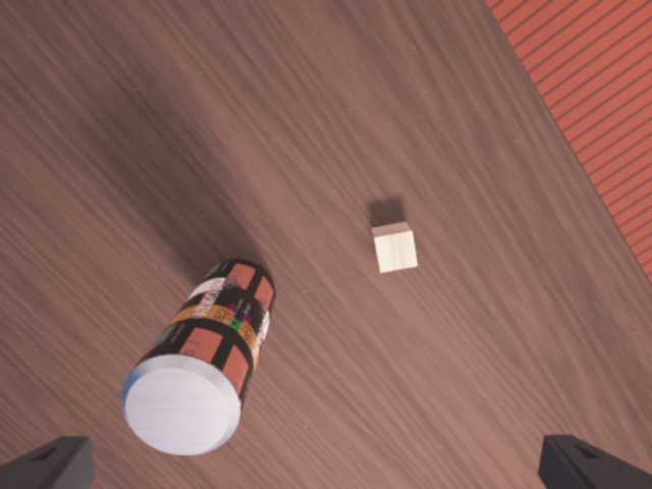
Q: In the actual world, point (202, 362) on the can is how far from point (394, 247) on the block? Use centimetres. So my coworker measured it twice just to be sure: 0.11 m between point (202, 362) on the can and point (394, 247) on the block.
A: 11
